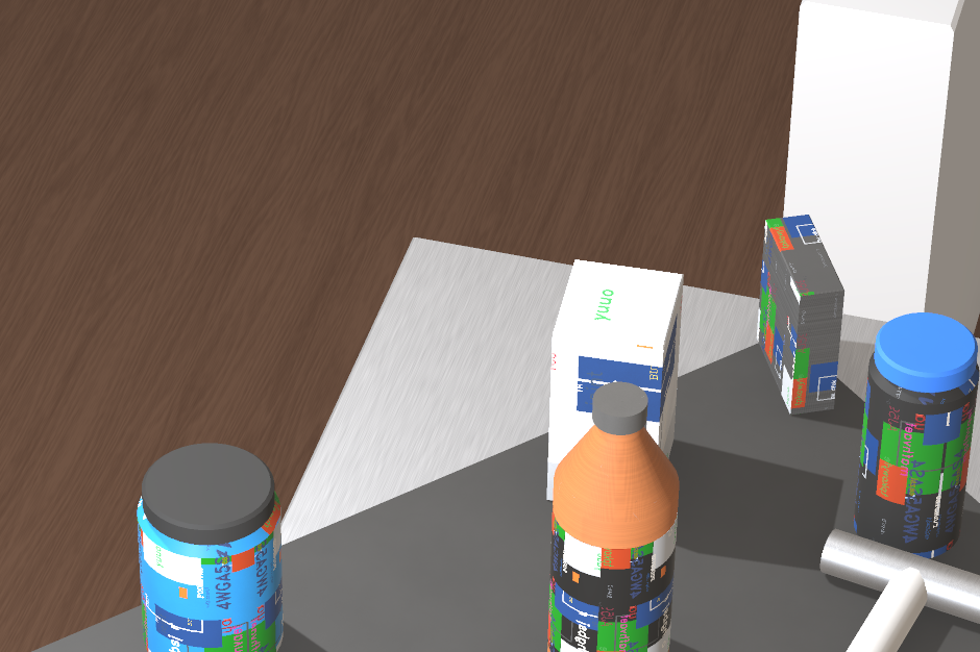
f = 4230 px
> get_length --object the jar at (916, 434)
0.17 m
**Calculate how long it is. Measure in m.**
0.17 m.

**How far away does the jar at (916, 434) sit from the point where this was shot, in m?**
2.86 m.

